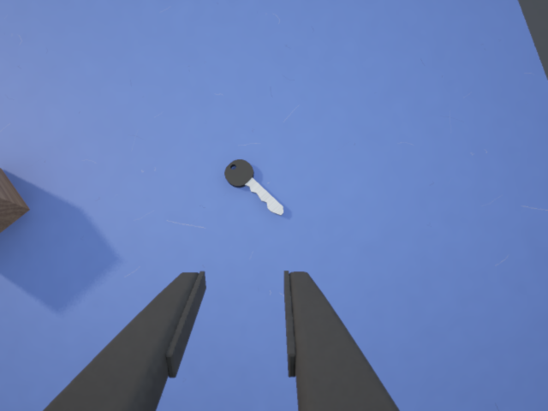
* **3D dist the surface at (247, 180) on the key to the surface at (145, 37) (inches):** 6.3
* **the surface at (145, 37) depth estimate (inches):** 10.3
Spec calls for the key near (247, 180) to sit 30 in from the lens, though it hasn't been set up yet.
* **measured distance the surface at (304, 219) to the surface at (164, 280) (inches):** 3.7
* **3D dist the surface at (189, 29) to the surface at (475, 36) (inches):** 8.7
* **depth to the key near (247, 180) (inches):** 8.2
